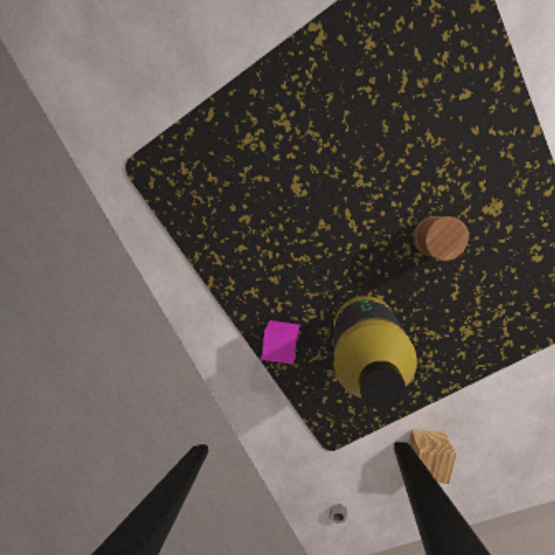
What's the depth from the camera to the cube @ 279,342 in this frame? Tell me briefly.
Depth: 31.5 centimetres.
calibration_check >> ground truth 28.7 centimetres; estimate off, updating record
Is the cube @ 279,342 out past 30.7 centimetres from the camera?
No.
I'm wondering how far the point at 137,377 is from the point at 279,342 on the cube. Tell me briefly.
I get 93.6 centimetres.
